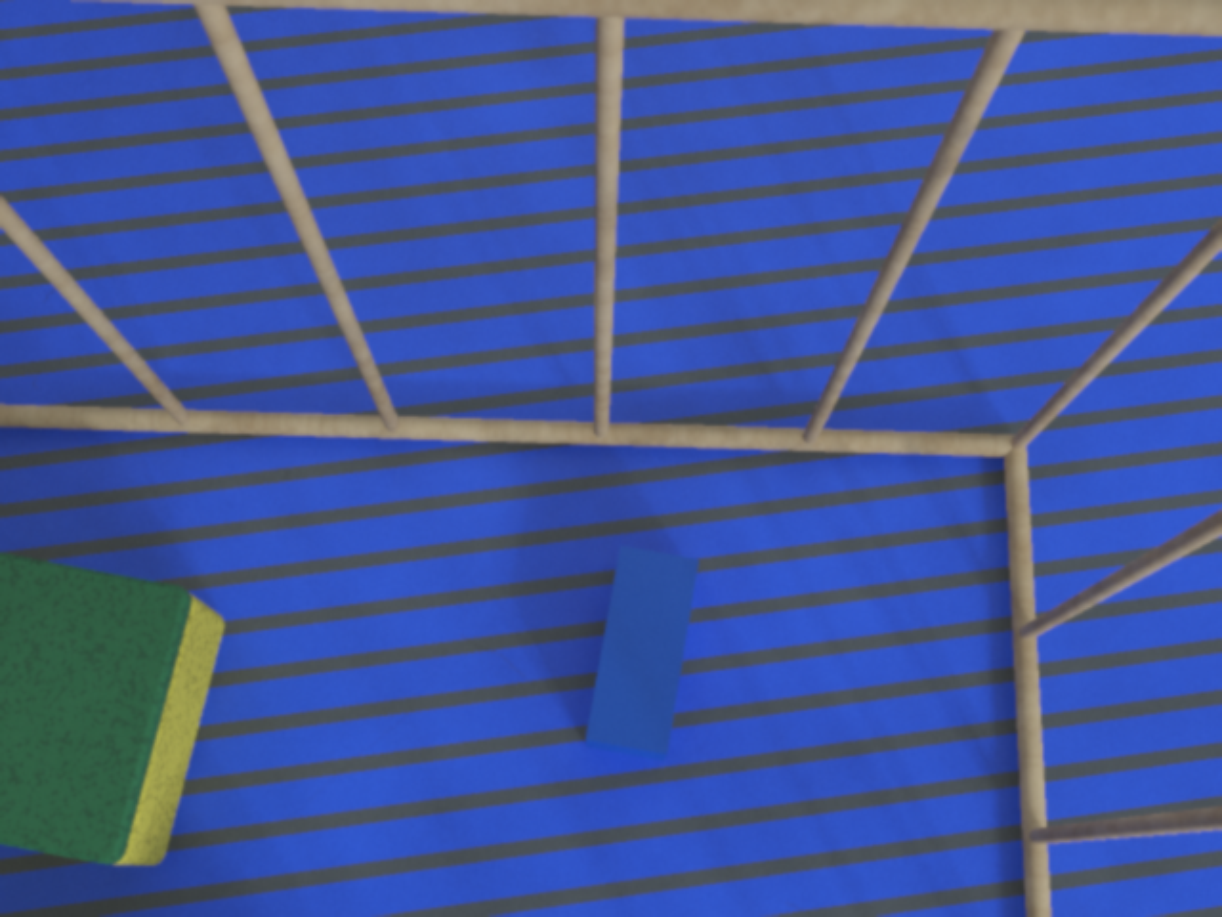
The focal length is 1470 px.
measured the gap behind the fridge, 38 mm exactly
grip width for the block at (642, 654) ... 18 mm.
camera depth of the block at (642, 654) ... 326 mm.
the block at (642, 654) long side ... 45 mm.
